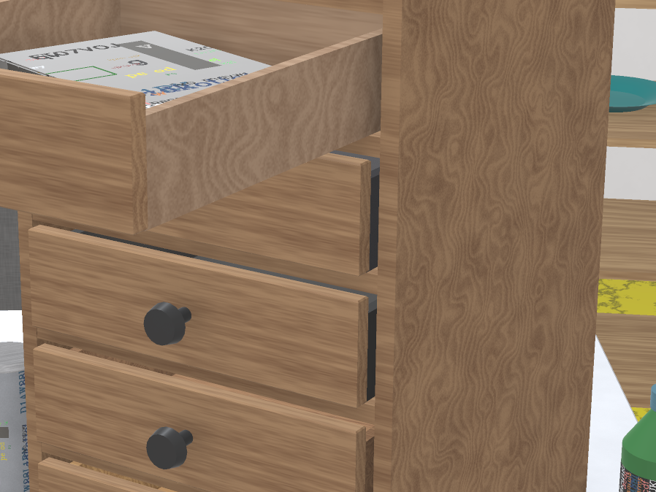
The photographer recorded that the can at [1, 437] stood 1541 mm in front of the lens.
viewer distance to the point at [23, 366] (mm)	1530
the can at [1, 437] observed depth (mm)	1541
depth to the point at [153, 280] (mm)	1373
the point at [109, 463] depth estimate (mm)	1464
